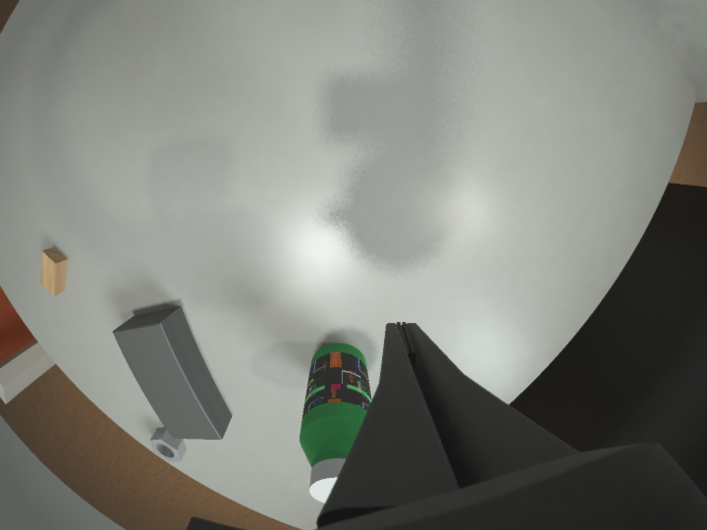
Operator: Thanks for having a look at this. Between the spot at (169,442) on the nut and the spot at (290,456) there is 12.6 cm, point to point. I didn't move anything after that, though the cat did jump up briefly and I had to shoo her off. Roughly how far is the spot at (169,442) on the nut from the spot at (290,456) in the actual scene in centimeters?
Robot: 12.6 cm
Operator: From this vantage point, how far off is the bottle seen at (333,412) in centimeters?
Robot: about 13.7 cm
